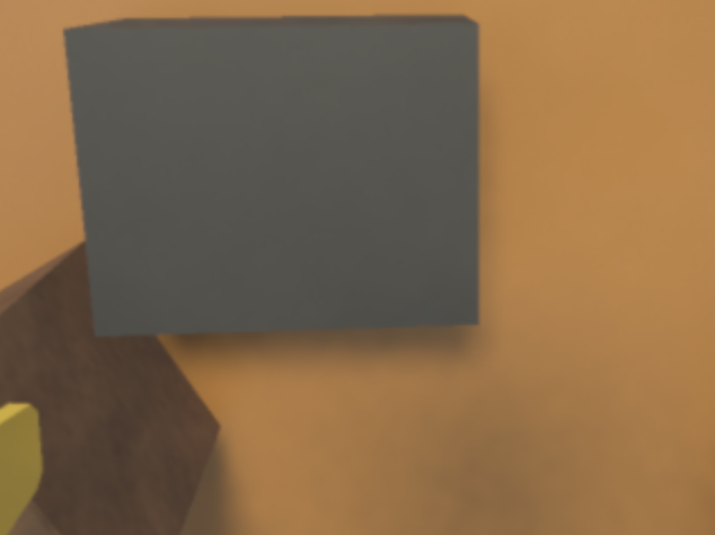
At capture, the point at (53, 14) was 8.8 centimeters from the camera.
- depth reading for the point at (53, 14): 8.8 centimeters
